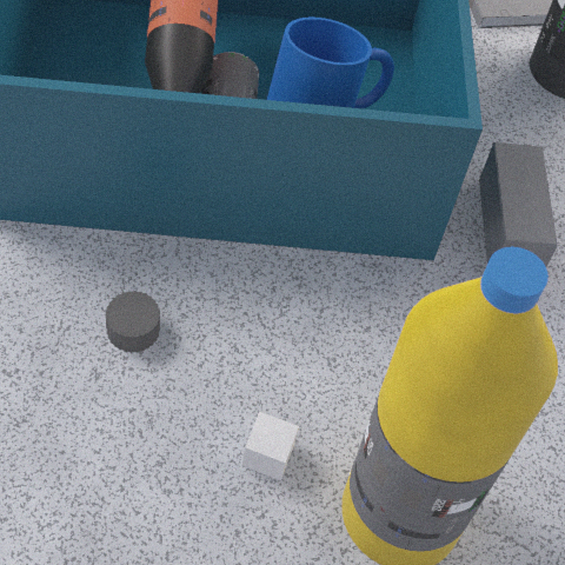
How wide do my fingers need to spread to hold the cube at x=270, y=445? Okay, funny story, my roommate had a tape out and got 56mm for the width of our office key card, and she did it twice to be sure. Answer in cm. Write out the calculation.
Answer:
Depth: about 75.9 cm
Edges: (249, 438), (290, 453)
Apparent size = sqrt((290 - 249)^2 + (453 - 438)^2) = 44 px
Focal length: about 1040 px
Actual size = depth * apparent size / focal length = 75.9 * 44 / 1040 = 3.2 cm
